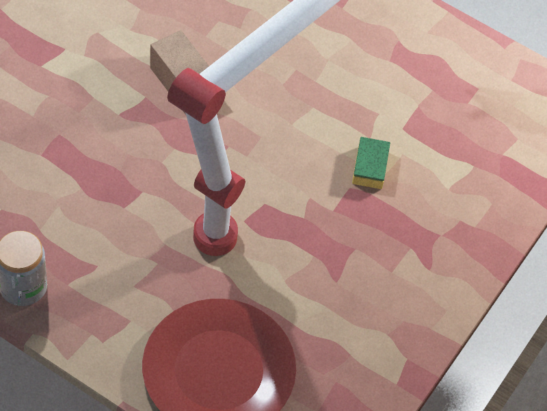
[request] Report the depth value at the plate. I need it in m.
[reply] Approximately 2.82 m.
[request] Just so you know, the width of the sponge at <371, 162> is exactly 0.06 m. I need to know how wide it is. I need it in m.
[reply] The answer is 0.06 m.
